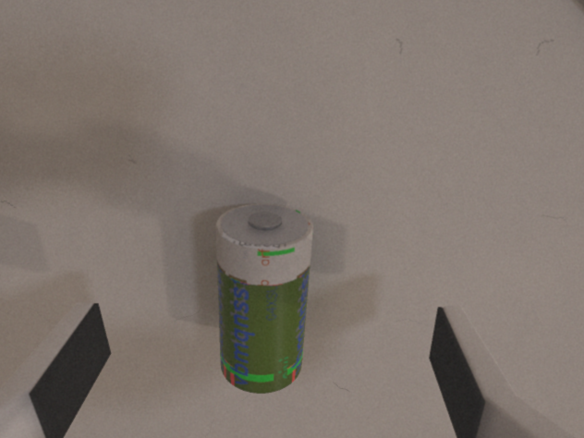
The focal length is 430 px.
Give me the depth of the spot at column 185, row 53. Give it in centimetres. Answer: approx. 11 centimeters
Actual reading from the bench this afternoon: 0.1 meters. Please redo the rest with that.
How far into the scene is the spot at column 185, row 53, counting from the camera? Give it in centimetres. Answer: 10 centimeters
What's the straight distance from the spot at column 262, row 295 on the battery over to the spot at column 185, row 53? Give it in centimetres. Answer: approx. 5.9 centimeters
